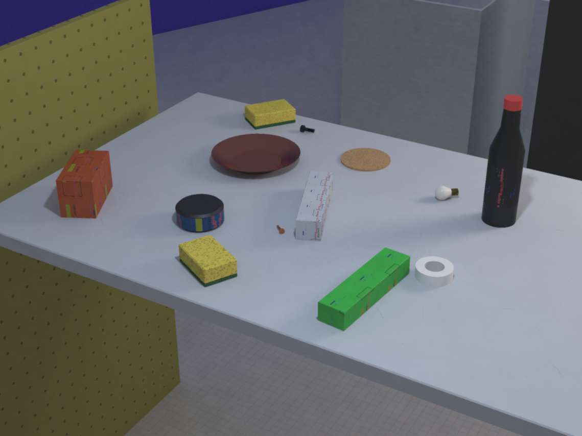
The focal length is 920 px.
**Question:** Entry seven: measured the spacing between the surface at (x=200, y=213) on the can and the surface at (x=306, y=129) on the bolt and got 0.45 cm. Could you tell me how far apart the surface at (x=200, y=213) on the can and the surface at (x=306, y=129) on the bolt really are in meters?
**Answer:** That 0.45 cm doesn't fit this picture. I'd estimate 0.45 m.

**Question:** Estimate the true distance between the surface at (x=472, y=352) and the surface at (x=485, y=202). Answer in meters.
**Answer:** 0.38 m

